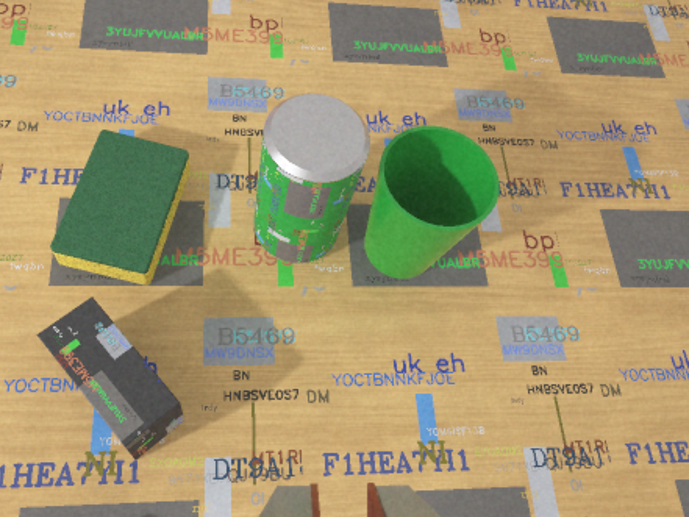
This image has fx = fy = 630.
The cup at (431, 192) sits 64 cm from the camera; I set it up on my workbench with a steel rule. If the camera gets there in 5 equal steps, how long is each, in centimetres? 12.8 cm
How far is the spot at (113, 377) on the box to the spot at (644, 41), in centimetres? 79.6 cm
